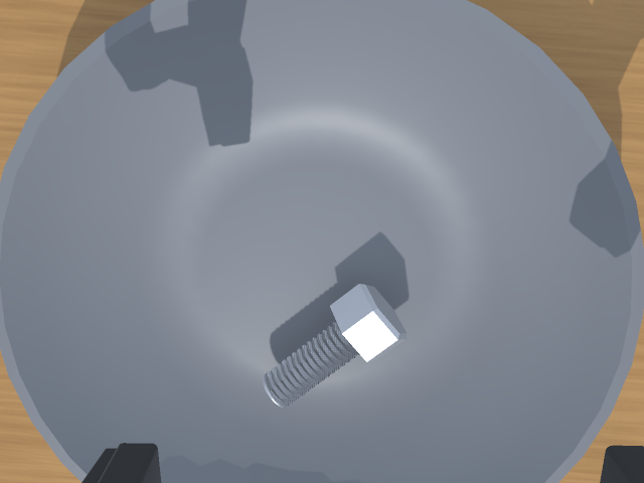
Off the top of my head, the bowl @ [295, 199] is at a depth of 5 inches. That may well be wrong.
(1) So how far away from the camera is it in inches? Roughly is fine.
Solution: 6 inches or so.
